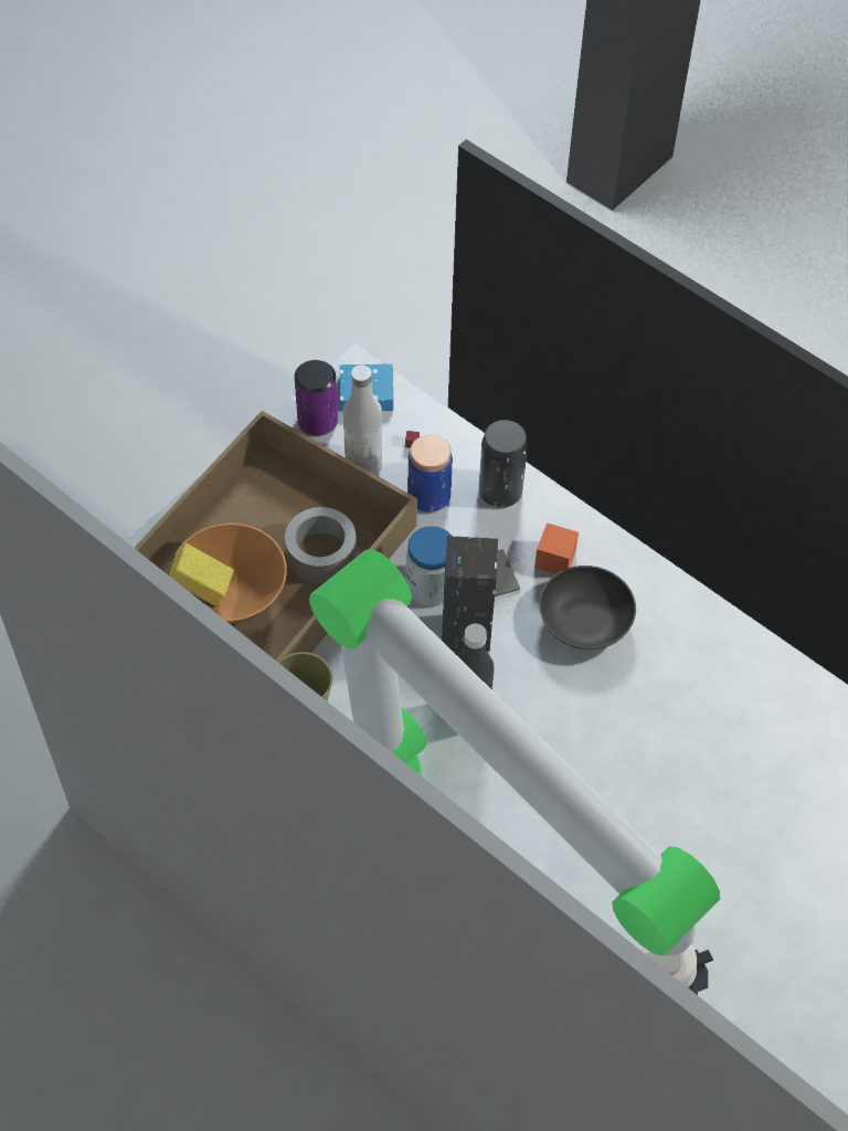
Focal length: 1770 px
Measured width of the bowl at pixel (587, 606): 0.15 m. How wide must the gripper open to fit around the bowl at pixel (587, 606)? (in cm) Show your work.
Real size = 15.0 cm (your figure)
So the width is 15.0 cm.
